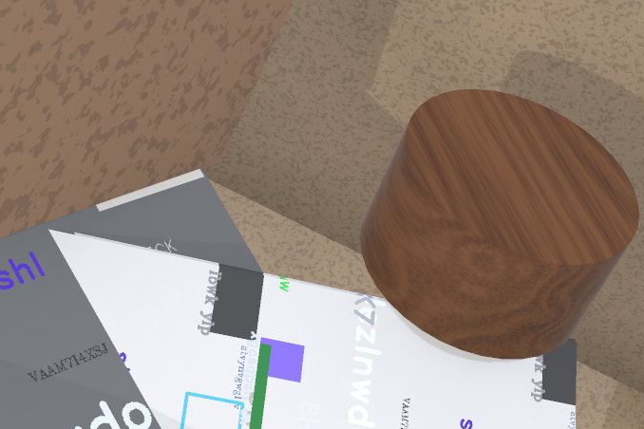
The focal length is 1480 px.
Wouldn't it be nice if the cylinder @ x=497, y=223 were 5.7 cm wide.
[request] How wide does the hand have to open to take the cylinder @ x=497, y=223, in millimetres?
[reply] 51mm
